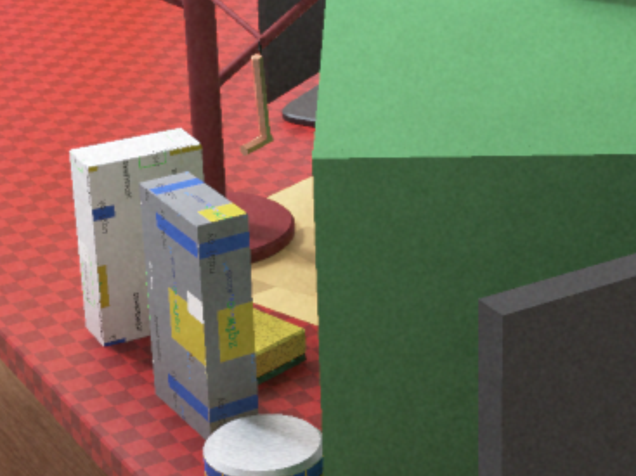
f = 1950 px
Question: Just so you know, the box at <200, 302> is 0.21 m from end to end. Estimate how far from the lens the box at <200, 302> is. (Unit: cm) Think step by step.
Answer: Physical span ≈ 21.0 cm (your figure)
Opposite edges: (191, 175), (211, 434)
Span in pixels = sqrt((211 - 191)^2 + (434 - 175)^2) = 260 px
Distance from the camera = focal length * physical span / span in pixels = 1950 * 21.0 / 260 = 157.5 cm
